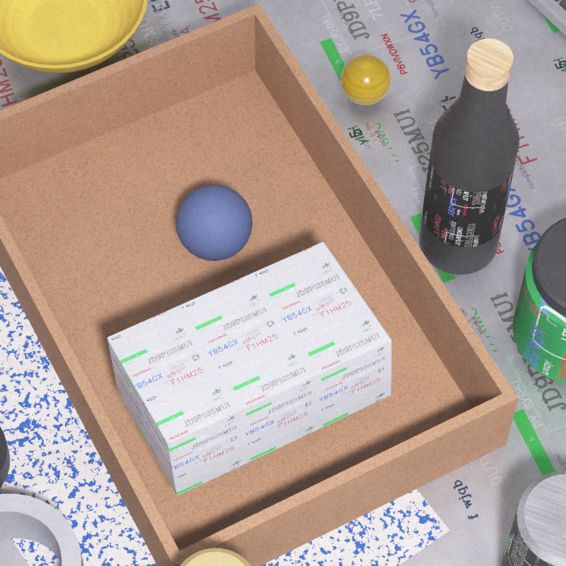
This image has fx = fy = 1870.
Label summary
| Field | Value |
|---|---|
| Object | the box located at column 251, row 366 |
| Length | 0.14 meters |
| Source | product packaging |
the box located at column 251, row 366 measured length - 0.14 meters.
